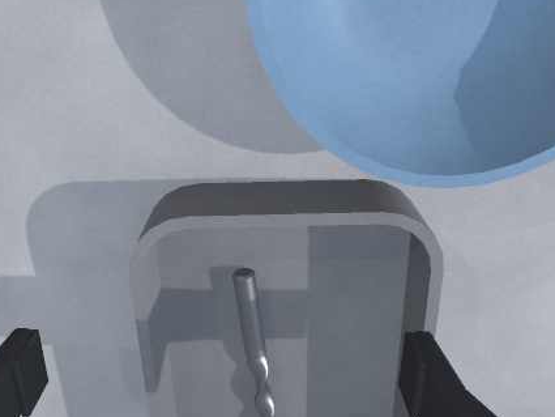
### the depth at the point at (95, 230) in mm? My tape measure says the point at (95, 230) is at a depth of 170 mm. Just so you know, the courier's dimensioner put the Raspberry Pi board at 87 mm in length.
170 mm.

